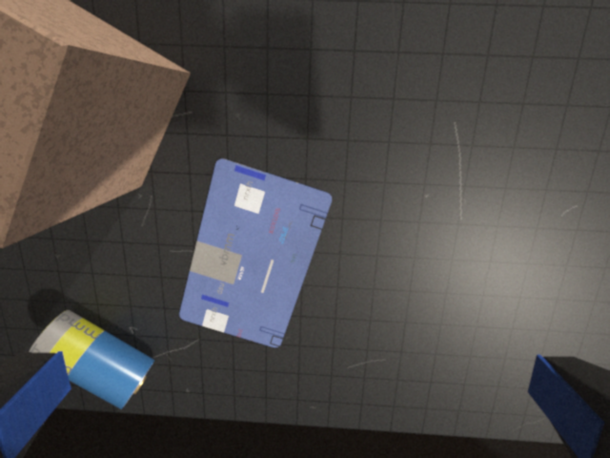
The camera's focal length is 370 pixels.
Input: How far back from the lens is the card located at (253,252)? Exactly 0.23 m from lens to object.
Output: I'll go with the given 0.23 m.
